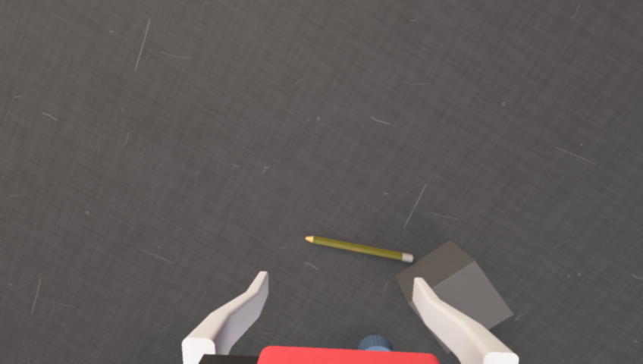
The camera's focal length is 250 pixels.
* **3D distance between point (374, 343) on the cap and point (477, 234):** 5 in
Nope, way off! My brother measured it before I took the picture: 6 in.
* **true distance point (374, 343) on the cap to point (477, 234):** 6 in
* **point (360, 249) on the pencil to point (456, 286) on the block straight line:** 3 in
